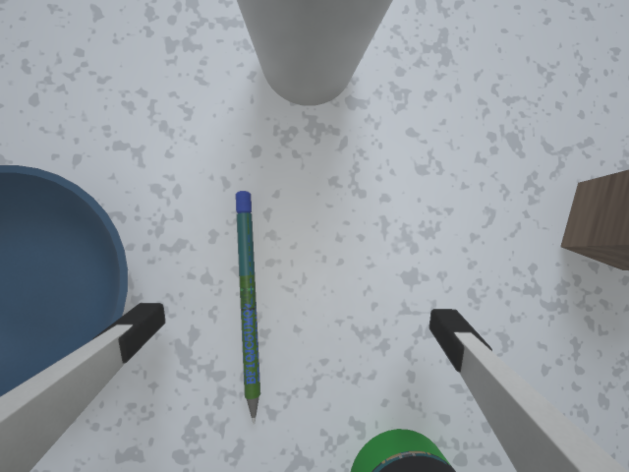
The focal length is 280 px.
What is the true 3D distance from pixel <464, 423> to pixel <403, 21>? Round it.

Approx. 20 cm.

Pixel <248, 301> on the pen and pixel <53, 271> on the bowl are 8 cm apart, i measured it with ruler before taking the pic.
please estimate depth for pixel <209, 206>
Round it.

Approx. 13 cm.

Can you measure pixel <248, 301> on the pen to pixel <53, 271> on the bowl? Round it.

8 cm.

